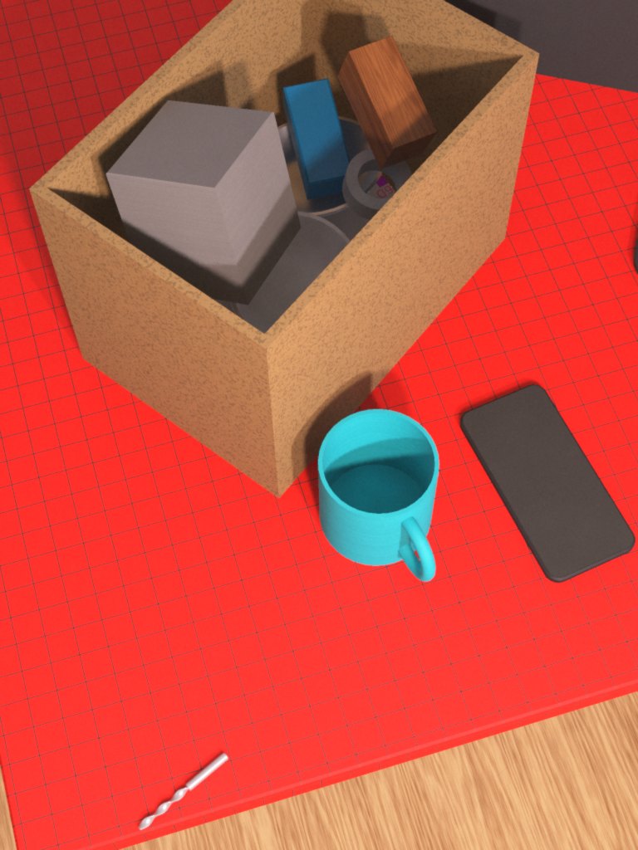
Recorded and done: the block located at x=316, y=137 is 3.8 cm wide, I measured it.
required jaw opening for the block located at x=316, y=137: 3.8 cm
